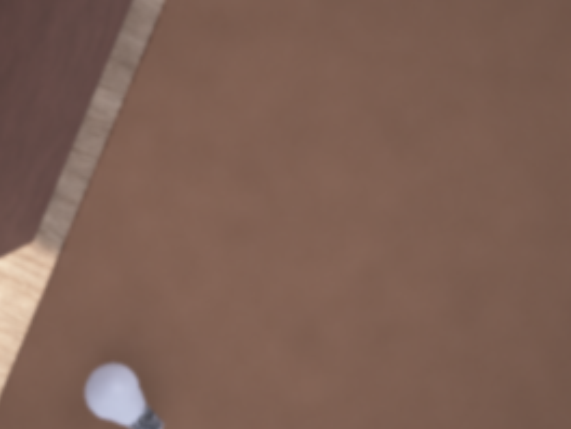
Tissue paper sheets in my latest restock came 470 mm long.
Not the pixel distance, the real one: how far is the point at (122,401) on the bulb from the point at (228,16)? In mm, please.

Roughly 228 mm in a straight line.

